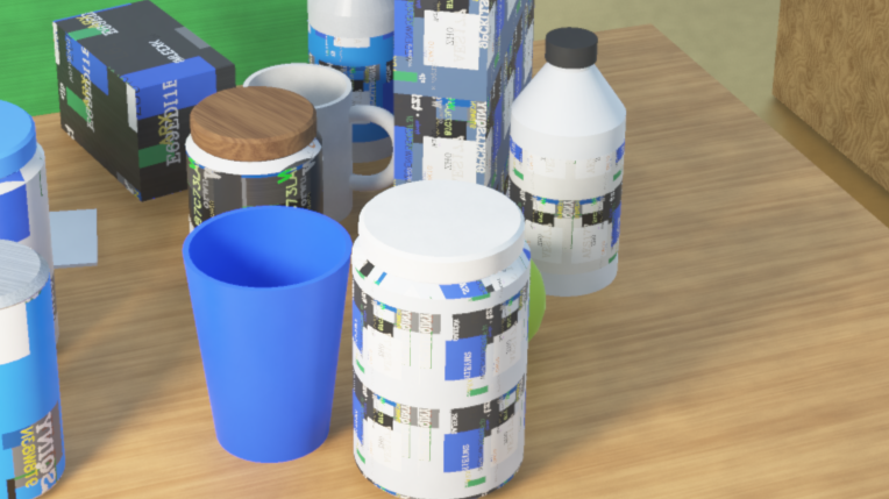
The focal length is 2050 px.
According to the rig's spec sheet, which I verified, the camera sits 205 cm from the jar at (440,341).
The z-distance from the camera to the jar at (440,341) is 205 cm.
